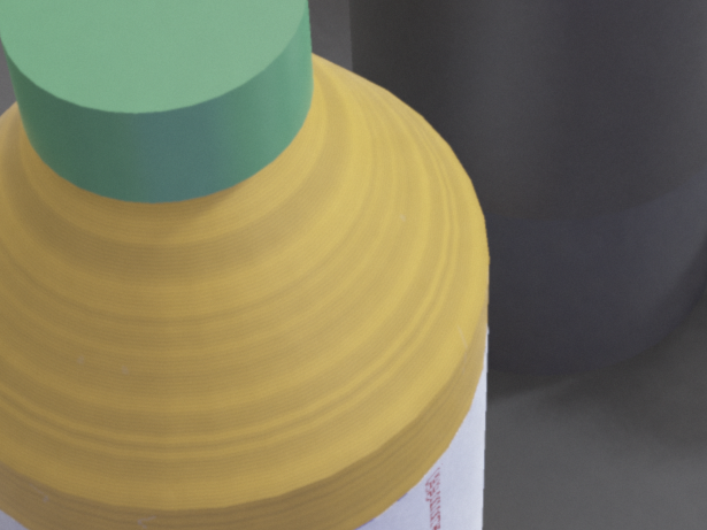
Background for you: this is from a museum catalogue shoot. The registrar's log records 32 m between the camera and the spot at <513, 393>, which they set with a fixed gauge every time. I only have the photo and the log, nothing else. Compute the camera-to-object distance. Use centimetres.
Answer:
That 32 m doesn't fit this picture. I'd estimate 31.9 centimeters.
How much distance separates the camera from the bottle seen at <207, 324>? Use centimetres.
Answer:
19.5 centimeters
